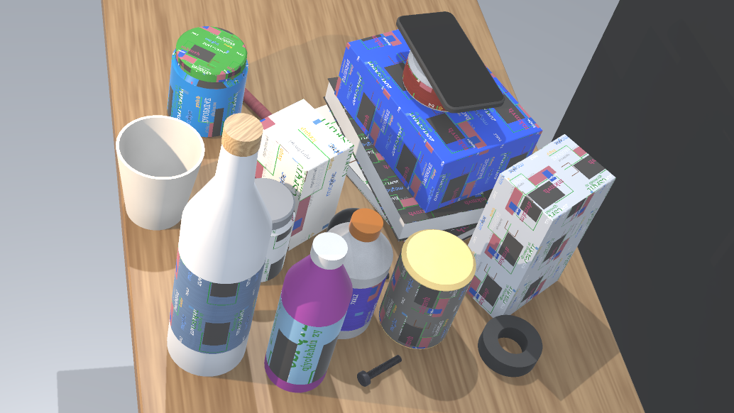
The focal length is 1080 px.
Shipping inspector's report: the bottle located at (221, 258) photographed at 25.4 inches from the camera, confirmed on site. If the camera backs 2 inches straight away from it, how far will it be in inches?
27.4

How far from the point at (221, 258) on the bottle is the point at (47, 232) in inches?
37.9

